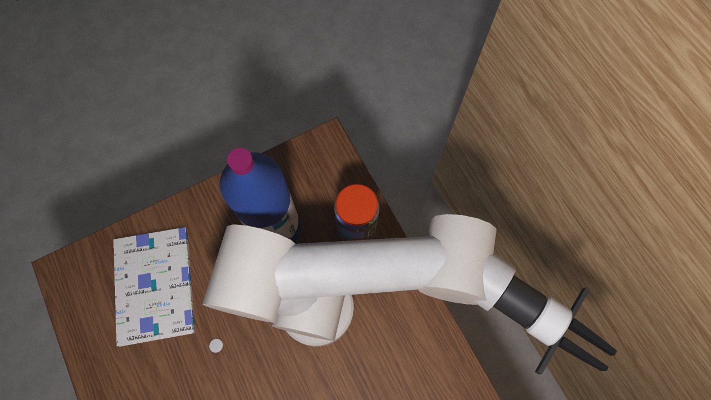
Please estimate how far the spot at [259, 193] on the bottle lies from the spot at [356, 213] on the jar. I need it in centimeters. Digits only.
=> 16.5
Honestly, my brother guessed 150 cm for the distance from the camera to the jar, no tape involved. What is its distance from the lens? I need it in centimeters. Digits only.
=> 78.4
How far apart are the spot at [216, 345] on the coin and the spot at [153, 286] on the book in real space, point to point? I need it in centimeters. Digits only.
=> 15
